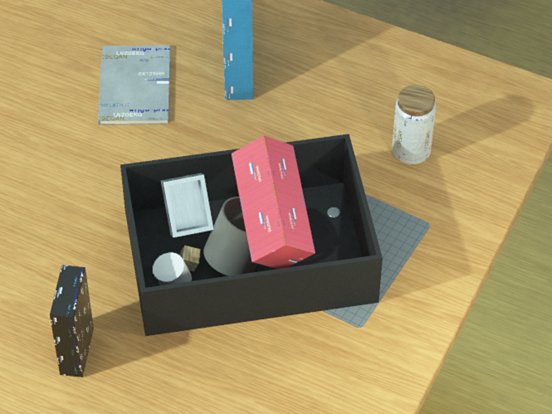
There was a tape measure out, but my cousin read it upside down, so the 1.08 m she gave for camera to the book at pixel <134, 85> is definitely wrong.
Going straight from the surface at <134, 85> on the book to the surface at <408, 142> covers 0.51 m.
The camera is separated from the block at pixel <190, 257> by 2.85 m.
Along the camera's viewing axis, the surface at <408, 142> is 2.98 m out.
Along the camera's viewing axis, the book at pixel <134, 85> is 3.12 m out.
